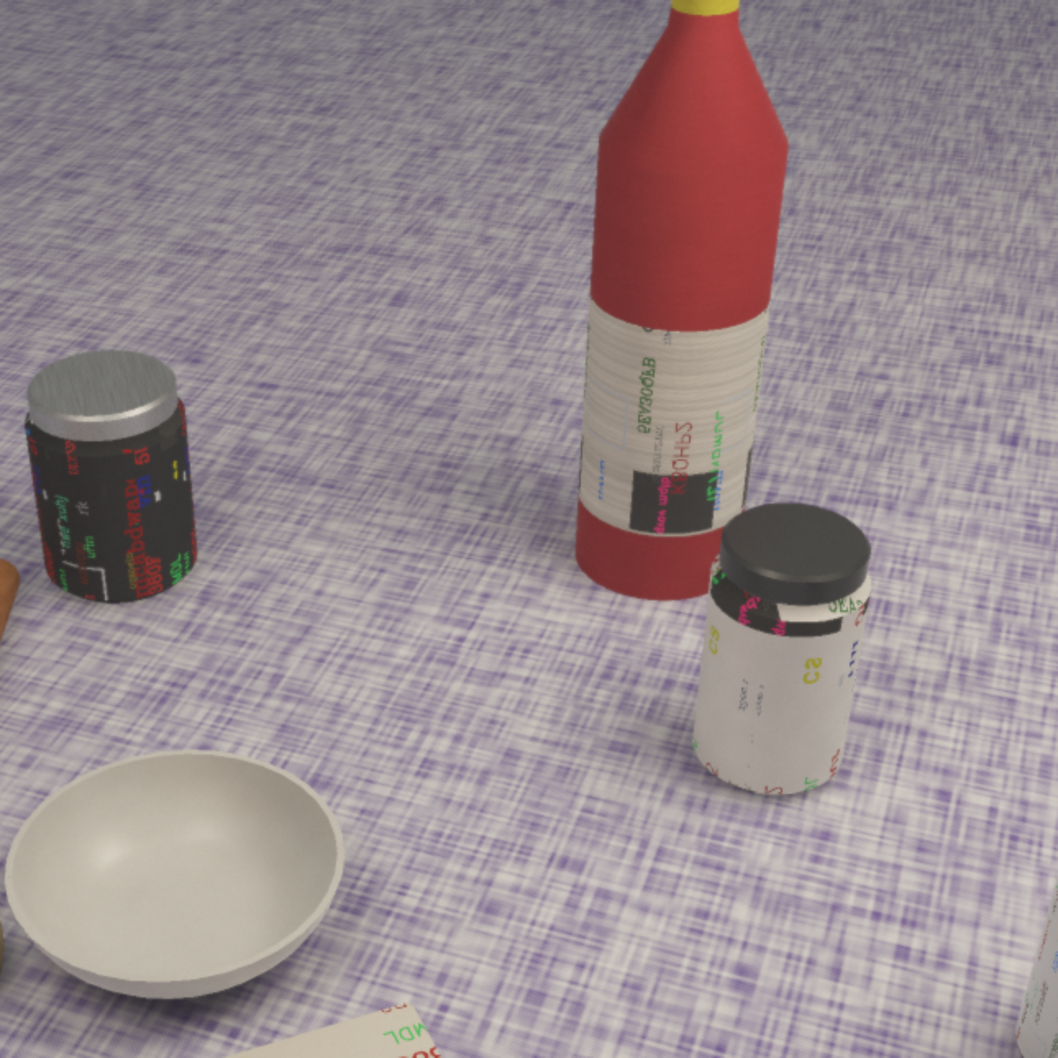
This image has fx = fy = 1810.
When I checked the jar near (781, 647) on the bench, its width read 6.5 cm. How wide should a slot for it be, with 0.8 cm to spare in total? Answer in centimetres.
7.3

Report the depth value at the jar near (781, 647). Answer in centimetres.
76.8

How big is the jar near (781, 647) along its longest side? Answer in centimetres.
13.1

